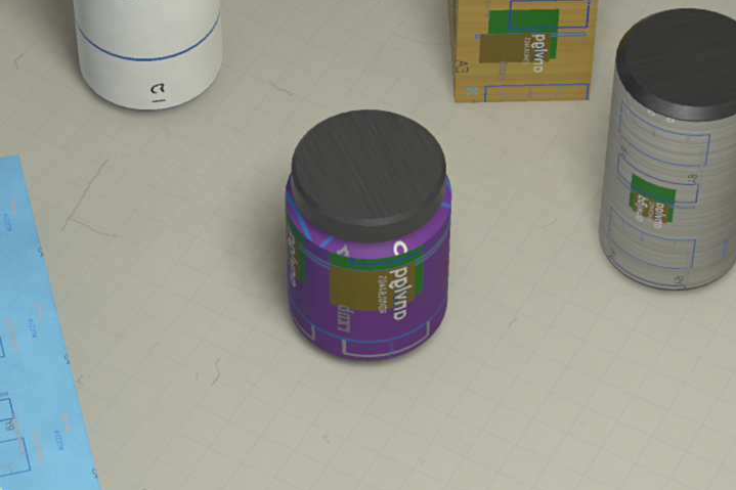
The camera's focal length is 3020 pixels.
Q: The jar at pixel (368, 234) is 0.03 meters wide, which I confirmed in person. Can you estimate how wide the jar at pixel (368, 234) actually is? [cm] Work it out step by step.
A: Physical size ≈ 3.0 cm (from the question)
There's nothing to calculate: the width is 3.0 cm.
